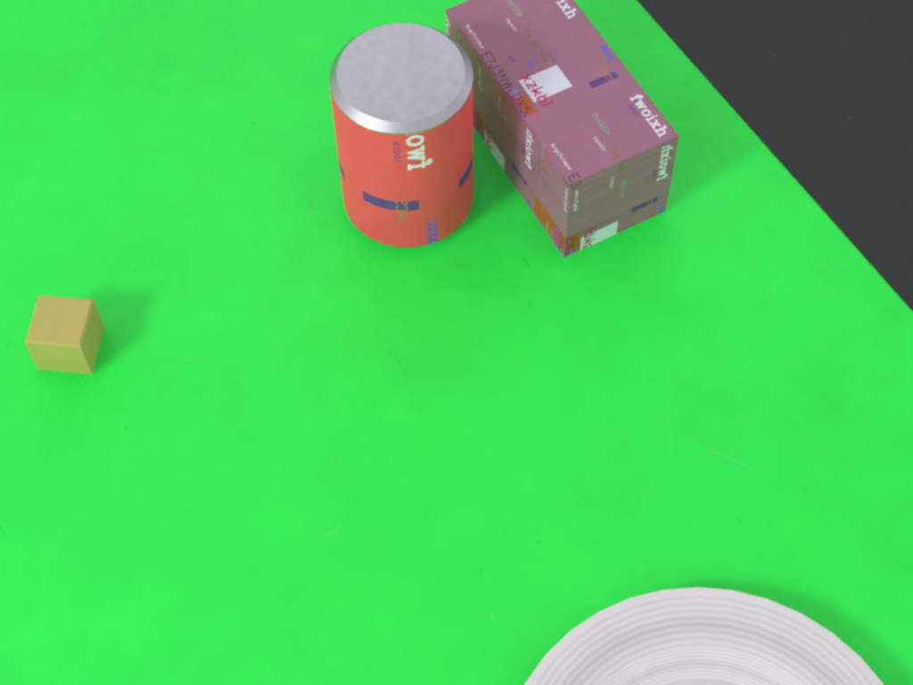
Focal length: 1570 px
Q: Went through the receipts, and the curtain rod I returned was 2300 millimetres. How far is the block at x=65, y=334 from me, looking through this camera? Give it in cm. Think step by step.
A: Physical size ≈ 3.8 cm
Opposite edges: (29, 331), (101, 337)
Size in pixels = √((101 - 29)² + (337 - 331)²) = 72 px
Distance from the camera = focal length × physical size / size in pixels = 1570 × 3.8 / 72 = 82.9 cm
